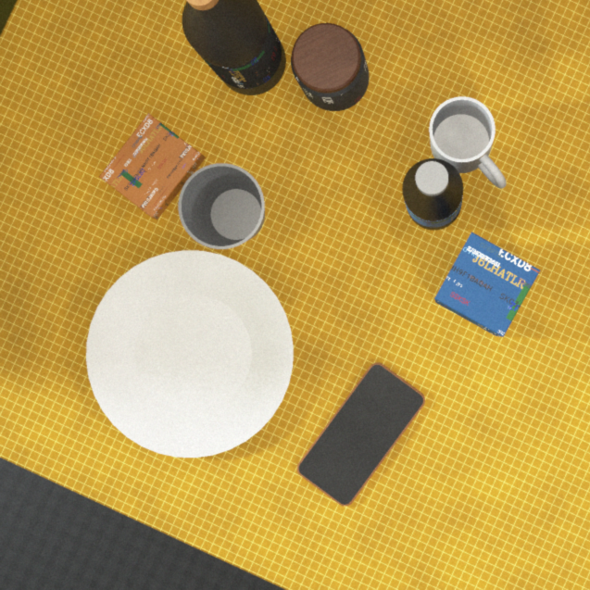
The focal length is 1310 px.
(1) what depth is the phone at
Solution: Depth: 1.4 m.
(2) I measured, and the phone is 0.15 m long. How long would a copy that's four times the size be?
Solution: That would be 0.6 m.
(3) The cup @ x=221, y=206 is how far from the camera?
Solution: The camera is 1.44 m from the cup @ x=221, y=206.
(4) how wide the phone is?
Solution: 0.07 m
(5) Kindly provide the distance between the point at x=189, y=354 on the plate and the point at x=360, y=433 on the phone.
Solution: 0.21 m
